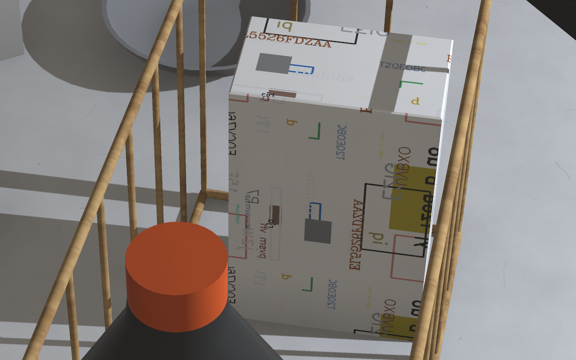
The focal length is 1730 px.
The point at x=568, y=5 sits 1506 millimeters from the camera.
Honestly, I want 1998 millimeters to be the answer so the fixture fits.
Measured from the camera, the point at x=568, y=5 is 1506 millimeters away.
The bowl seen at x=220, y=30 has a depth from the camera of 1078 millimeters.
